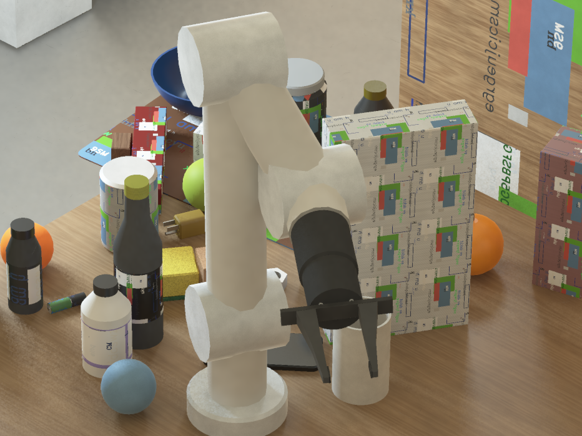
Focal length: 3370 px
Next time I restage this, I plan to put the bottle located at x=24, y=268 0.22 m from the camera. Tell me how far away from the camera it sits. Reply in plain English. About 4.18 m.
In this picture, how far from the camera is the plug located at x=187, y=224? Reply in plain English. Its depth is about 4.35 m.
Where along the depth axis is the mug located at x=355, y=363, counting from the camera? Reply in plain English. Looks like 4.04 m.
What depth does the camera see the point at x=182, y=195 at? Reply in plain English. The point at x=182, y=195 sits about 4.44 m away.
